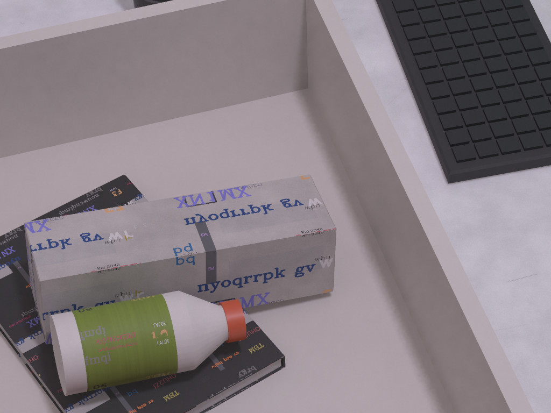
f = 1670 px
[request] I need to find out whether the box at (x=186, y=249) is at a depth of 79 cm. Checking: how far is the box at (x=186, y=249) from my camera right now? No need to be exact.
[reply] about 121 cm
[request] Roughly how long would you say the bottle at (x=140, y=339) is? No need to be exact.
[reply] about 14 cm
